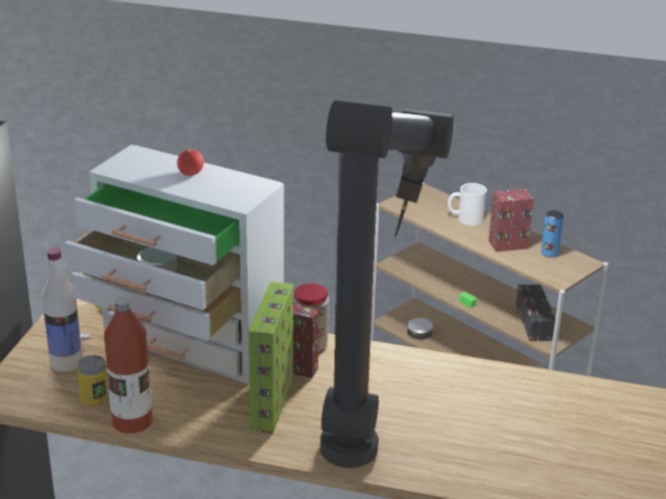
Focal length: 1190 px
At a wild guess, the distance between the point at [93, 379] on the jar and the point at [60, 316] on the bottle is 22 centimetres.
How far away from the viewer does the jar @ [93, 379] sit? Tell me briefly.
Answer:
The jar @ [93, 379] is at a depth of 259 centimetres.
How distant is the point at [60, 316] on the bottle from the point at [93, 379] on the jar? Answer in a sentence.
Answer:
A straight line from the point at [93, 379] on the jar to the point at [60, 316] on the bottle would be 18 centimetres long.
